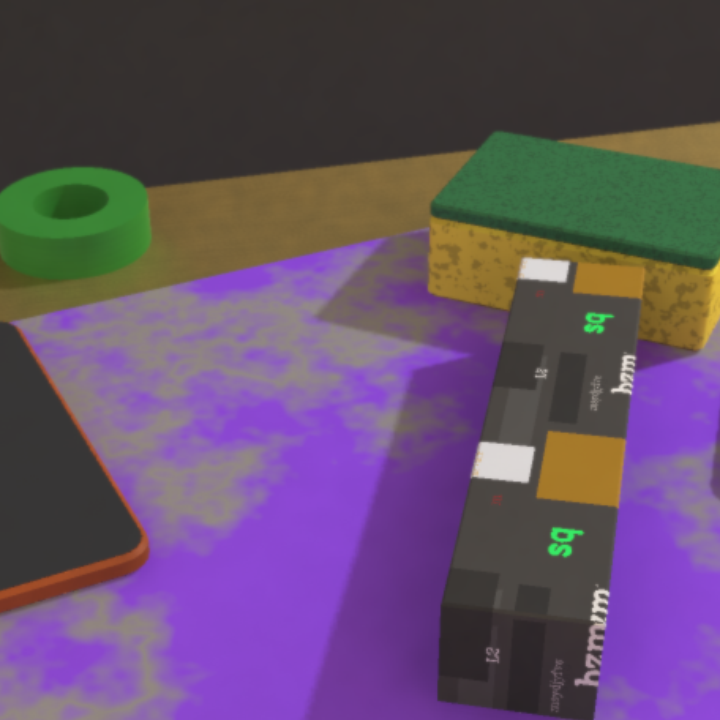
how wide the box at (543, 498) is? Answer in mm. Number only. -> 43
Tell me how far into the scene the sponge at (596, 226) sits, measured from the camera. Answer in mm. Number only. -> 588
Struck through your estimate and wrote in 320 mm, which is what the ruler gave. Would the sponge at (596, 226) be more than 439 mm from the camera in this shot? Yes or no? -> No
